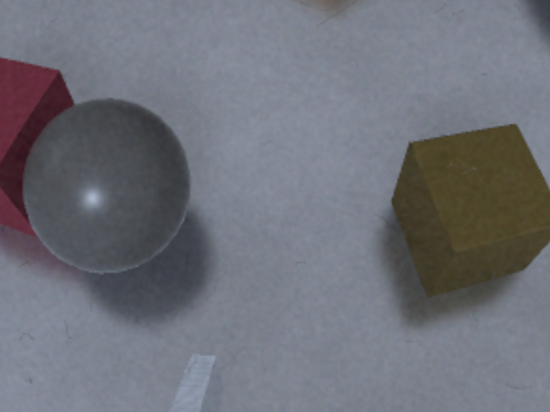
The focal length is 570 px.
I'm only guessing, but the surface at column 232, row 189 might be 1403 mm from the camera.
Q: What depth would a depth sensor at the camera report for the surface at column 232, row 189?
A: approximately 216 mm
